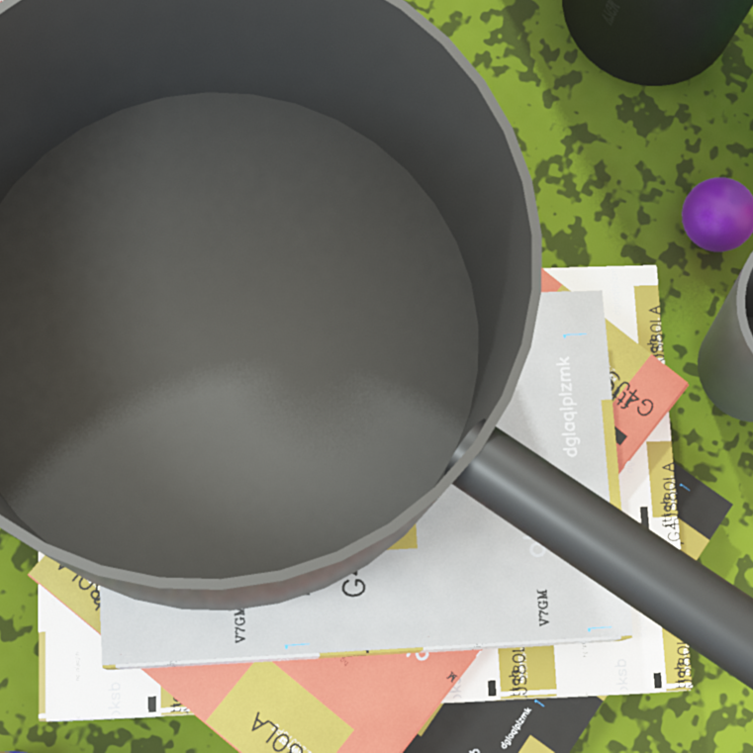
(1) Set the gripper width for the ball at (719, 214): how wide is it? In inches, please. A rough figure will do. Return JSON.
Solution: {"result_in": 1}
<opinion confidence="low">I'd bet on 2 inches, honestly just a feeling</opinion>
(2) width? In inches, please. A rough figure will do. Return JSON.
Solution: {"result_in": 1}
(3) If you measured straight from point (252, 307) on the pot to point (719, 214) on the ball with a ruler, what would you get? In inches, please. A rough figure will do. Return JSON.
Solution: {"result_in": 8}
